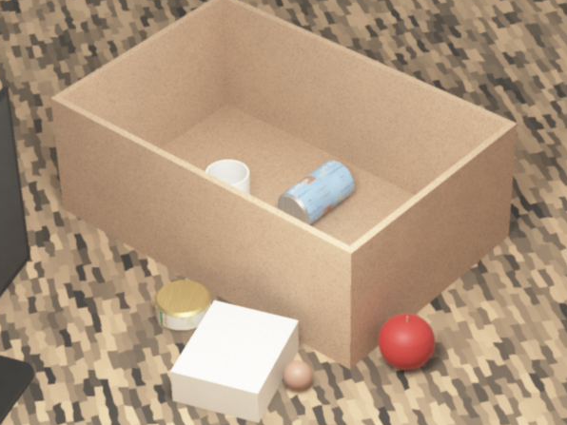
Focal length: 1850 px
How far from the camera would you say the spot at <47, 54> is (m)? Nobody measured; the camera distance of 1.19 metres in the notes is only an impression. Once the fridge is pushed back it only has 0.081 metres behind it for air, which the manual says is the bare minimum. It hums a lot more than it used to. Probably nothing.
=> 3.38 metres
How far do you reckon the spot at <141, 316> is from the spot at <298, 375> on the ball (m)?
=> 0.3 metres
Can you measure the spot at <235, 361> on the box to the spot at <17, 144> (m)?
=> 0.73 metres
